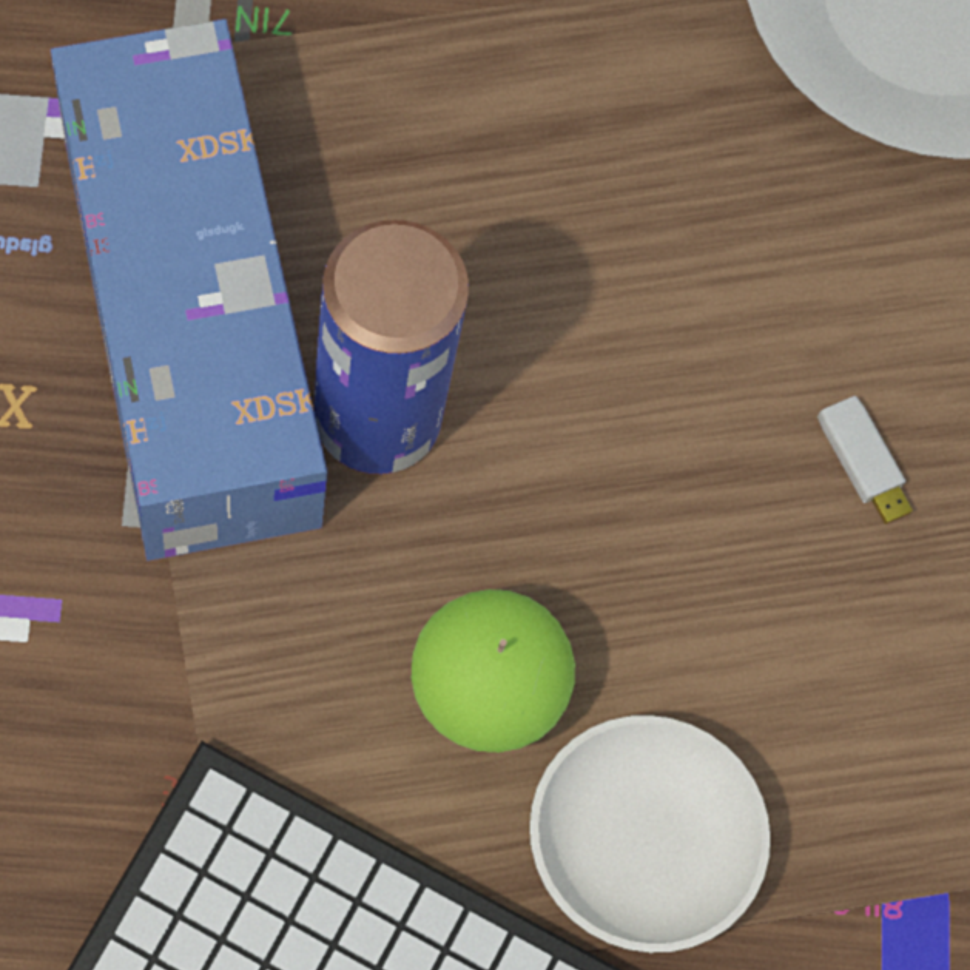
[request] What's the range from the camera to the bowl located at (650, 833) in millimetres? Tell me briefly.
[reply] 937 millimetres, roughly.
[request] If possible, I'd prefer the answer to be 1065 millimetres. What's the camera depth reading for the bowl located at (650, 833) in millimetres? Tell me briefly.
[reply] I'd estimate 937 millimetres.
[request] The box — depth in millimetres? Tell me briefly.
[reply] I'd say 937 millimetres.
